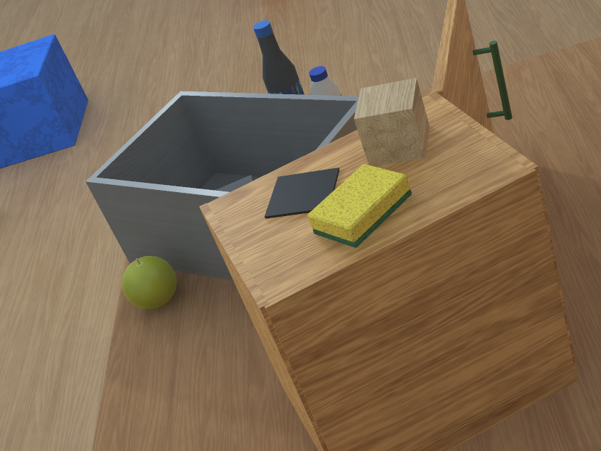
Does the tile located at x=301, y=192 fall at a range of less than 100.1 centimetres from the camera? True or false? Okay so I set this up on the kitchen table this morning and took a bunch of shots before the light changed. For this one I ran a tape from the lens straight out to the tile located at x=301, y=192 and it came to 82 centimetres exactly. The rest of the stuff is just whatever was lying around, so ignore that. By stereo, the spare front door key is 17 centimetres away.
true
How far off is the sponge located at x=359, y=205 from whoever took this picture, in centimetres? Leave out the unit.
74.4
